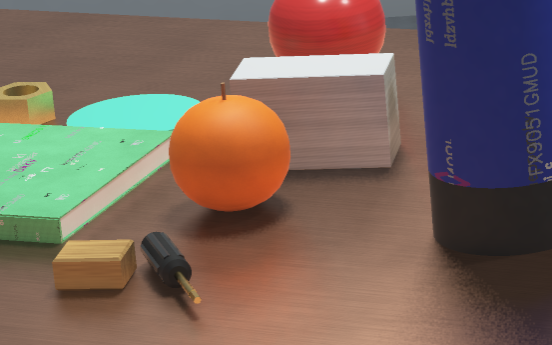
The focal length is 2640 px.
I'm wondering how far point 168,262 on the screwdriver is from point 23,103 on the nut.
roughly 0.34 m
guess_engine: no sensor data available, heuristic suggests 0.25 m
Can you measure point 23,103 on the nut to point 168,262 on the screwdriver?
roughly 0.34 m
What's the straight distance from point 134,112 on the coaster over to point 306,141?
roughly 0.18 m
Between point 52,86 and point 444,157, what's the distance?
roughly 0.47 m
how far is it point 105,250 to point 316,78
roughly 0.21 m
